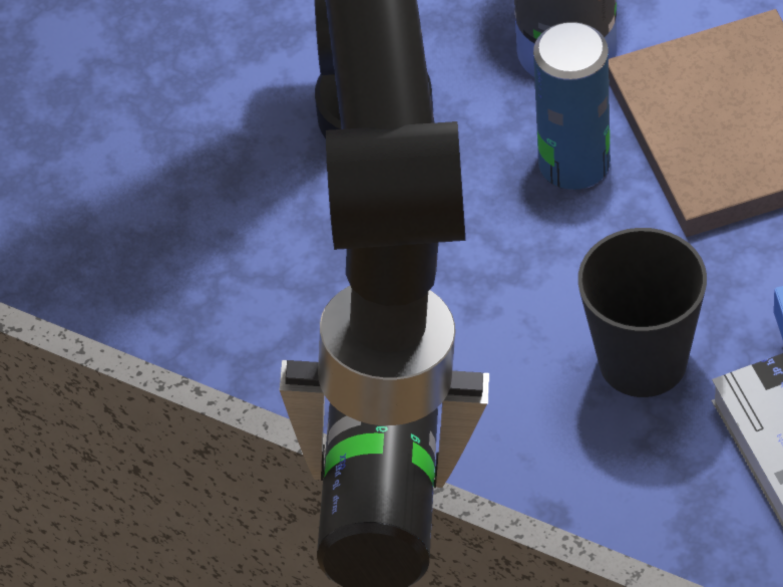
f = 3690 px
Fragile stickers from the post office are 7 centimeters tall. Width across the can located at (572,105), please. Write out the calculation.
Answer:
Depth ≈ 264.9 cm
Edge pixels: (536, 107), (609, 105)
Apparent size = sqrt((609 - 536)^2 + (107 - 105)^2) = 73 px
Real size = depth * apparent size / focal length = 264.9 * 73 / 3690 = 5.2 cm
